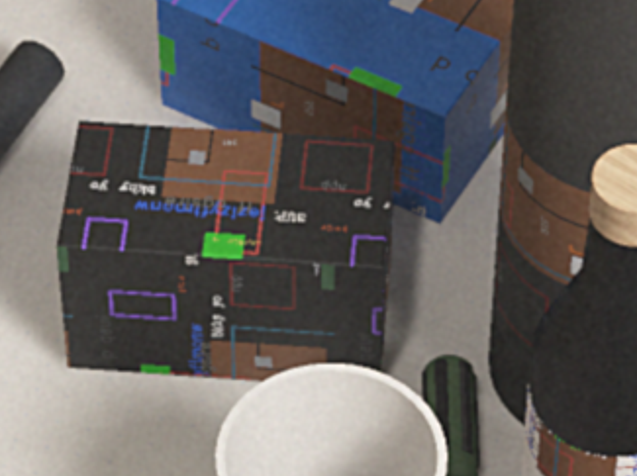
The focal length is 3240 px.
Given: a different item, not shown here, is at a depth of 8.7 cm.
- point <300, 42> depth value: 133.5 cm
